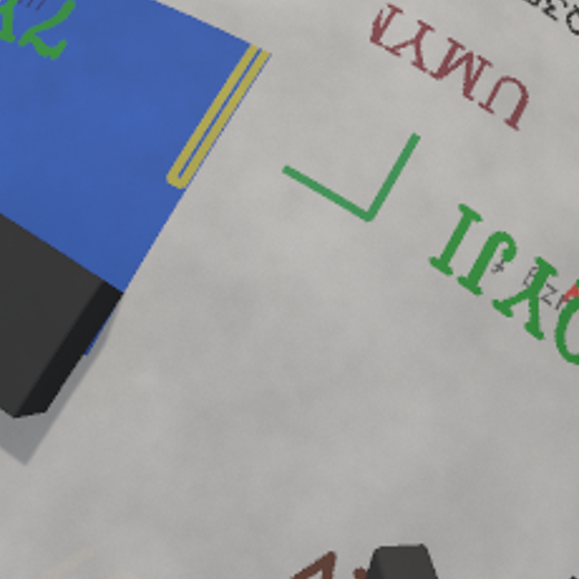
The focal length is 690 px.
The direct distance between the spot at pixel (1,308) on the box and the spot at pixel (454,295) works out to 17.8 cm.
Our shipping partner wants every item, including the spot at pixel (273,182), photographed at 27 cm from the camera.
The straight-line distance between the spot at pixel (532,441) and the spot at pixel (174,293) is 16.2 cm.
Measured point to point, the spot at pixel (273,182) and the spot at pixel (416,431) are 11.7 cm apart.
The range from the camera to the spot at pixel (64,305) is 23.3 cm.
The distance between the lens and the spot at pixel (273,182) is 28.6 cm.
